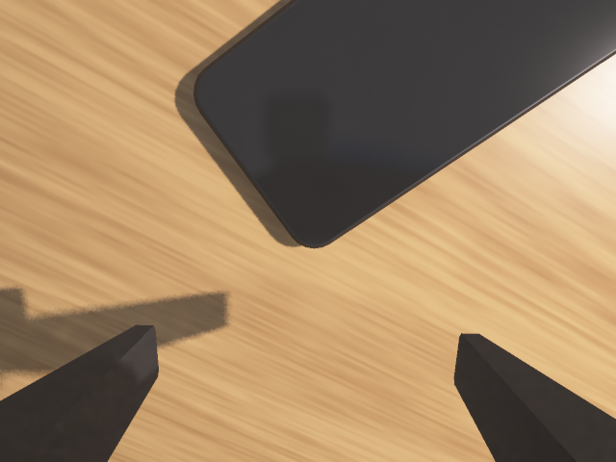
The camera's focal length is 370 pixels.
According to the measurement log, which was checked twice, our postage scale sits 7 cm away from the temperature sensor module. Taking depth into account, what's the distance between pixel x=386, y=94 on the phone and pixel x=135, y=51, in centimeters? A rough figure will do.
9

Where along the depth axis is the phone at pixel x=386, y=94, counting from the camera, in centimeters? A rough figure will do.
12

